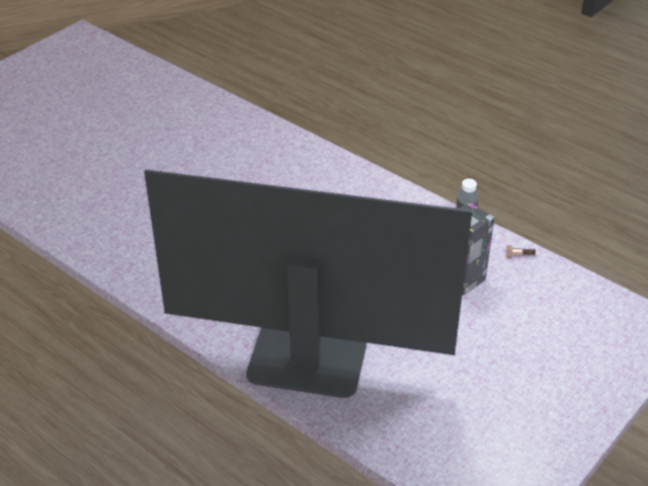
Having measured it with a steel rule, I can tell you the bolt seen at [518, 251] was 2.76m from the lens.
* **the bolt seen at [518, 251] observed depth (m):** 2.76
